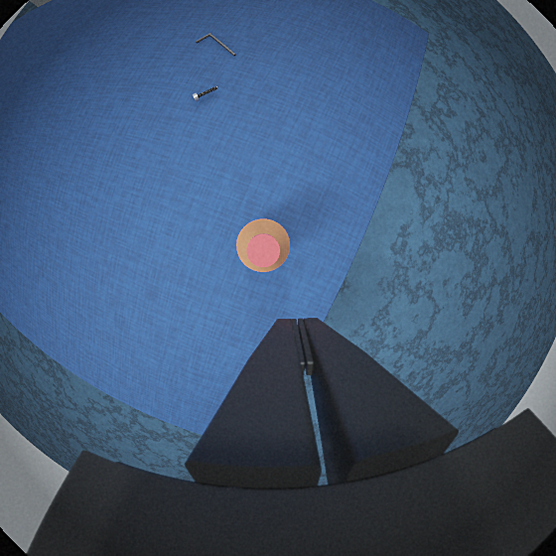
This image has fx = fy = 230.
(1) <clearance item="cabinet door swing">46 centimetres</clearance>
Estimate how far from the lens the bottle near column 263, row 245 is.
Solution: 20.6 centimetres.
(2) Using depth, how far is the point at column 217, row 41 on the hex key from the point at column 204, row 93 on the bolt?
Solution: 12.8 centimetres.
